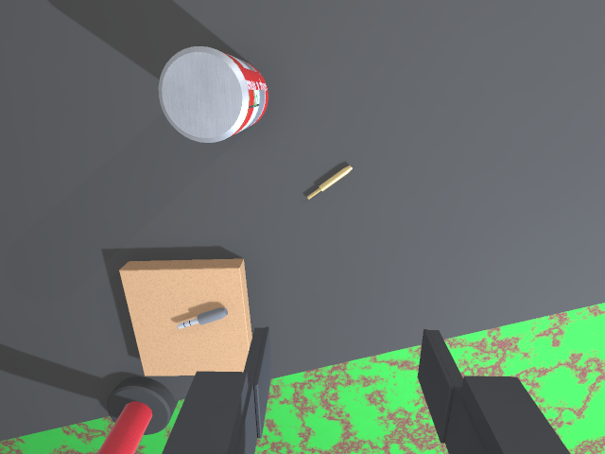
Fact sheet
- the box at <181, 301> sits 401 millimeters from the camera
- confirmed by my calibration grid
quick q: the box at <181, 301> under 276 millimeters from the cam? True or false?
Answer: False
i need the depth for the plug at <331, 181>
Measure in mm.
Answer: 365 millimeters
